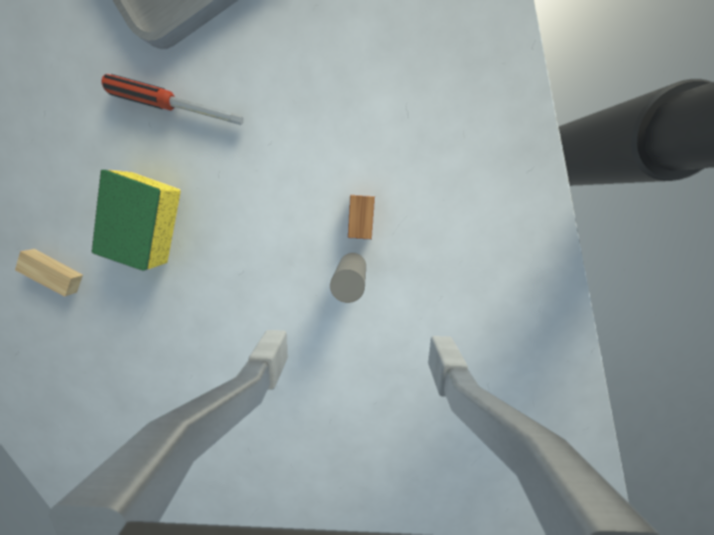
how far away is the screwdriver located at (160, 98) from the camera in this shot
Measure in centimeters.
28.5
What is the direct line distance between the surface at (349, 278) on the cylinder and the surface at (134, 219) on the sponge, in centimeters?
23.5
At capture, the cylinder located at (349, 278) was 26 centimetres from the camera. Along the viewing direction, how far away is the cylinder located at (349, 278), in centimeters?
26
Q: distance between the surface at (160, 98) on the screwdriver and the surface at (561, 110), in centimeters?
99.7
